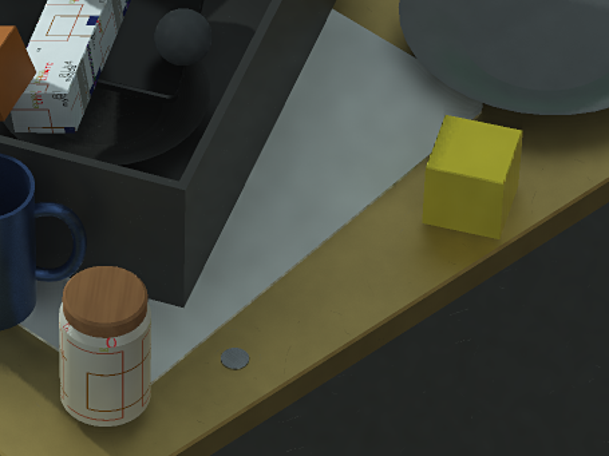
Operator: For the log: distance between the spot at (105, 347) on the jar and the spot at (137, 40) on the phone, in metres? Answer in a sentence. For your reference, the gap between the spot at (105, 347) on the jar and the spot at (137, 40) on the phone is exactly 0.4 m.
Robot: I get 0.4 m.
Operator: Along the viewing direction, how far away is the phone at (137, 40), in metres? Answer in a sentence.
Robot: The camera is 4.04 m from the phone at (137, 40).
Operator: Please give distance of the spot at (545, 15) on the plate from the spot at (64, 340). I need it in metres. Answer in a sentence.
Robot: It comes to 0.62 m.
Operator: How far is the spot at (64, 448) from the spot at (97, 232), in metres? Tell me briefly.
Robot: Straight line: 0.19 m.
